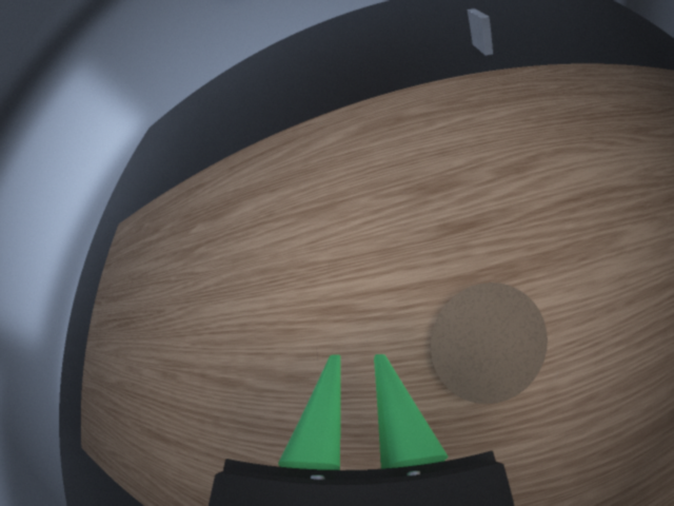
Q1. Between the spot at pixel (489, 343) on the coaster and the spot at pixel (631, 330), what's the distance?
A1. roughly 131 mm

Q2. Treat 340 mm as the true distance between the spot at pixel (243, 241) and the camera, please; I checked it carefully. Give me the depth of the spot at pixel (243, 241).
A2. According to the information above, 340 mm.

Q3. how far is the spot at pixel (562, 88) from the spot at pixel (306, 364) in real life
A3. 493 mm

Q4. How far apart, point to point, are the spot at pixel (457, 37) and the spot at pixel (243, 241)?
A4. 2762 mm

